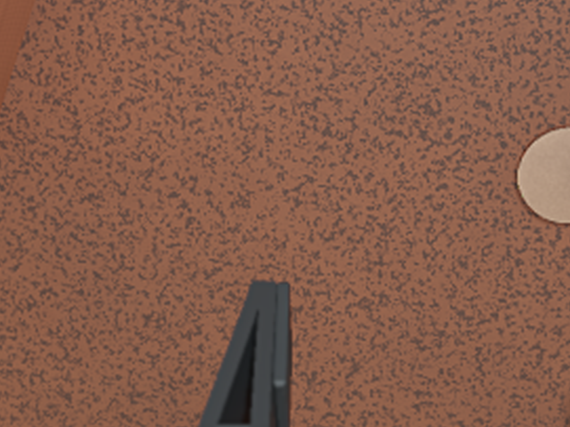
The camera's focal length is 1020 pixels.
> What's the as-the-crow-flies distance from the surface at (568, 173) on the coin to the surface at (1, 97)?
about 12.1 cm
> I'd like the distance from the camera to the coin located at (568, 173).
about 20.6 cm
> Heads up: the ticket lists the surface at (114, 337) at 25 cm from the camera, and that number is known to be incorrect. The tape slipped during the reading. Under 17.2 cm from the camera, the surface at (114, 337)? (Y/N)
N
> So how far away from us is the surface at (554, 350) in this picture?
about 22.4 cm
